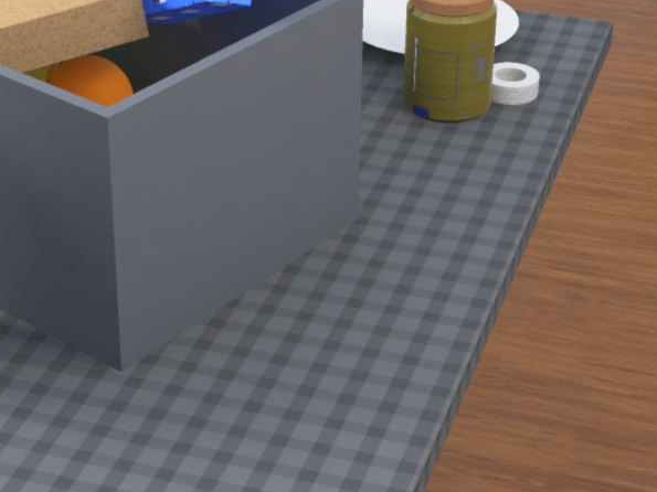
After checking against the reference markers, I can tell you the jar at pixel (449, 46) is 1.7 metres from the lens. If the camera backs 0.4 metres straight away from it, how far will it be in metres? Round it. 2.1 metres
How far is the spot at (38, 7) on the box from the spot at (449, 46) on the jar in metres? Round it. about 0.4 metres
